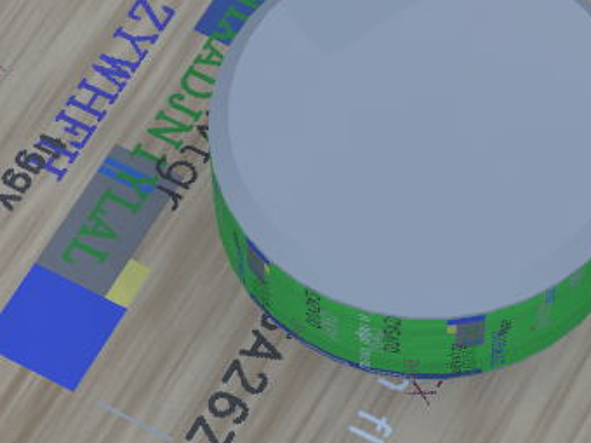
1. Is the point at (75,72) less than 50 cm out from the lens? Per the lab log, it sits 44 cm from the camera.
Yes
